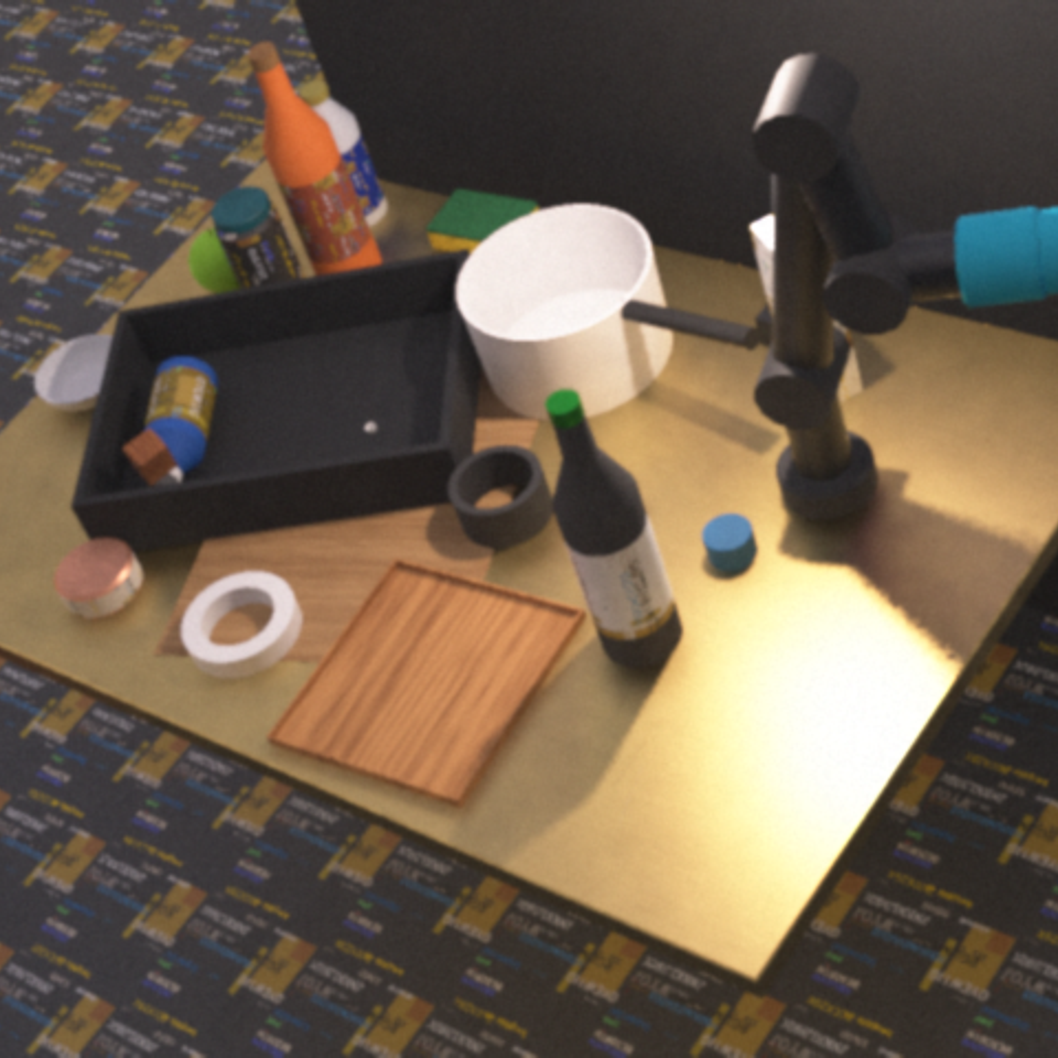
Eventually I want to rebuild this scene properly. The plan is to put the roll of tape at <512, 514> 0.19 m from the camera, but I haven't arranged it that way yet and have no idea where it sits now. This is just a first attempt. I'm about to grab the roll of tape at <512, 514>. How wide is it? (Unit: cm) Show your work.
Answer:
Distance ~ 228.1 cm
Edge pixels: (458, 512), (544, 480)
Span in the image = sqrt((544 - 458)**2 + (512 - 480)**2) = 92 px
Focal length ~ 2380 px
Real span = distance * span in the image / focal length = 228.1 * 92 / 2380 = 8.8 cm
